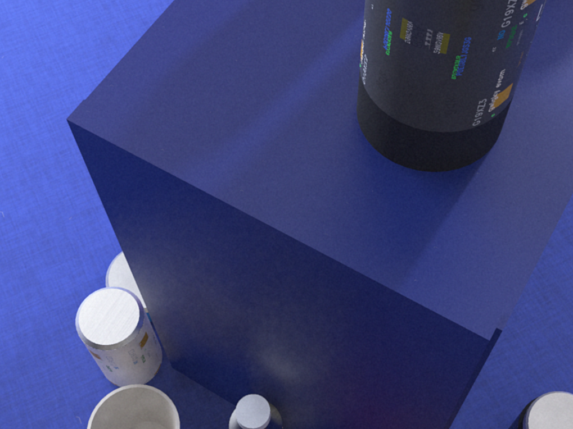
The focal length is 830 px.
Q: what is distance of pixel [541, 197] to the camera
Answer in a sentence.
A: That's 0.471 metres.
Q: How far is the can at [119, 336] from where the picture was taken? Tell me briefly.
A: Roughly 0.788 metres.
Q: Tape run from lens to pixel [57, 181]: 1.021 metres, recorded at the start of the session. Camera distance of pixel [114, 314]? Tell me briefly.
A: Depth: 0.8 metres.
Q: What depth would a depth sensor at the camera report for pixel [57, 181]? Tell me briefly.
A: Using the given value, 1.021 metres.
